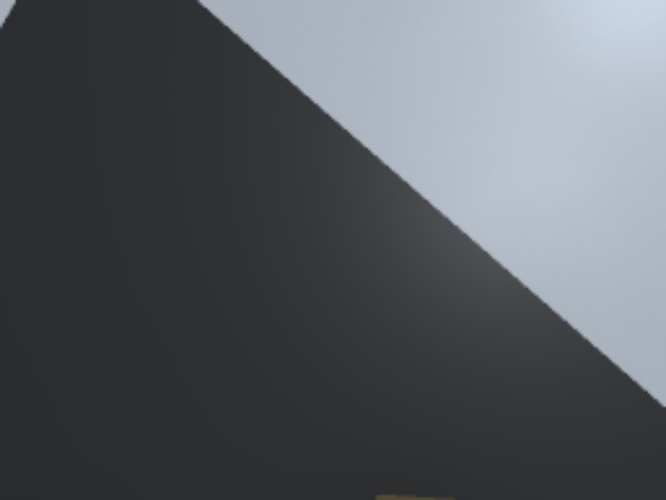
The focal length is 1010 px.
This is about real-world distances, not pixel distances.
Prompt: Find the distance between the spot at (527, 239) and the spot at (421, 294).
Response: about 2.7 cm

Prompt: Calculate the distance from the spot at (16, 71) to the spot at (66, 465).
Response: about 10.2 cm

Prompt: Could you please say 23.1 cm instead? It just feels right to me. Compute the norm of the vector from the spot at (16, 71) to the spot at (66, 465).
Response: about 10.2 cm

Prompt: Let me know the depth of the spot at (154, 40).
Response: about 23.3 cm

